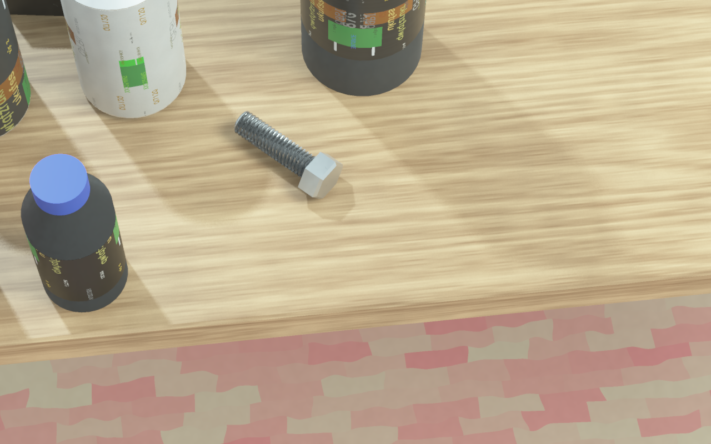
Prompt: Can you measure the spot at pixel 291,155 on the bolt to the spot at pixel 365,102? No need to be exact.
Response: 0.07 meters.

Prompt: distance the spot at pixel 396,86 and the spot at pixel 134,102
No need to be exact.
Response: 0.16 meters.

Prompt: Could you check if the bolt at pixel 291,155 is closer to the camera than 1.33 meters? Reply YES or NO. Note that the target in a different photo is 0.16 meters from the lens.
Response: YES.

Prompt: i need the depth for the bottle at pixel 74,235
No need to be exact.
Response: 0.91 meters.

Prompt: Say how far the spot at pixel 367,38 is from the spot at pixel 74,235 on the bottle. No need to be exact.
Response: 0.21 meters.

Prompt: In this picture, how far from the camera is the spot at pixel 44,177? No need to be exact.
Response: 0.89 meters.

